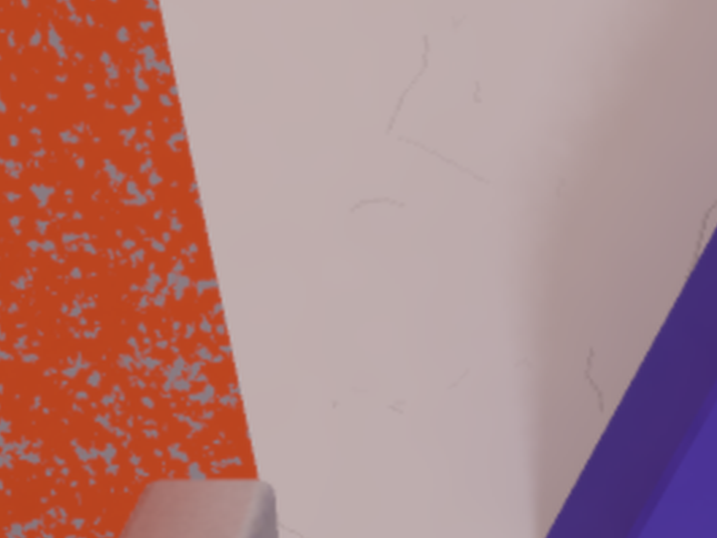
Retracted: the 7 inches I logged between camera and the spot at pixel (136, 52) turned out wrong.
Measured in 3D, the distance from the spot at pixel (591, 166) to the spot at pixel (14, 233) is 3 inches.
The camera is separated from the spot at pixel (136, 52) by 6 inches.
